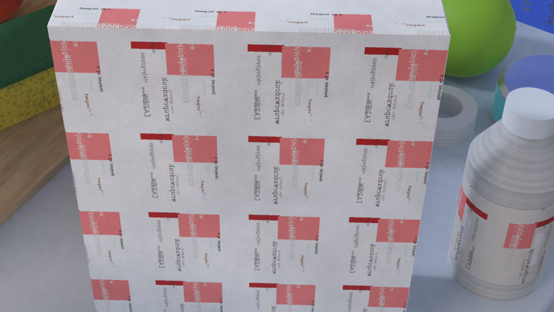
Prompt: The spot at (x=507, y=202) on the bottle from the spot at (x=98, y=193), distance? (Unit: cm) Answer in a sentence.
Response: The distance is about 22.2 centimetres.

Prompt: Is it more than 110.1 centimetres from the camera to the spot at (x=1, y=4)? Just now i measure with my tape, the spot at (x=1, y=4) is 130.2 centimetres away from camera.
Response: yes

